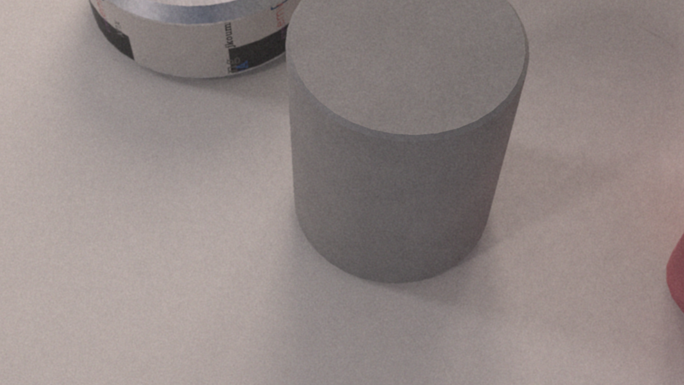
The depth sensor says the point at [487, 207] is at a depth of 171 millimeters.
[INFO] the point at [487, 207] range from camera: 171 millimeters
